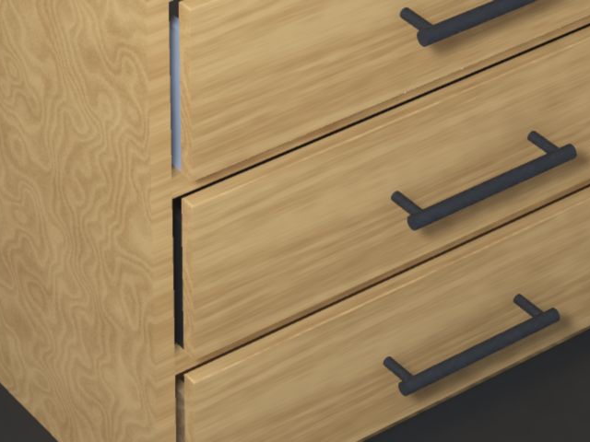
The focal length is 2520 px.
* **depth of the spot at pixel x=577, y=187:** 1.83 meters
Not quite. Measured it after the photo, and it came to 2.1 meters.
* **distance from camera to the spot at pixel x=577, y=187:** 2.1 meters
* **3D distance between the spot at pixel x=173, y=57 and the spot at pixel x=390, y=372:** 0.41 meters
